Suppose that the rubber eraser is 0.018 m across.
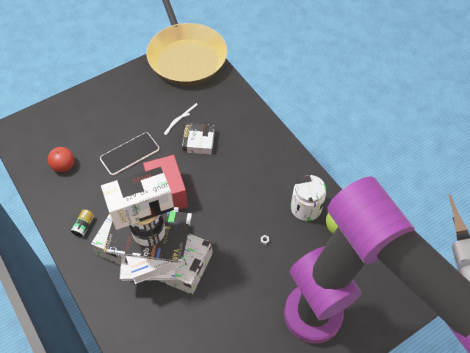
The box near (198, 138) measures 0.08 m across.
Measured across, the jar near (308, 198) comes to 0.07 m.
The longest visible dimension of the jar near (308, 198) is 0.12 m.
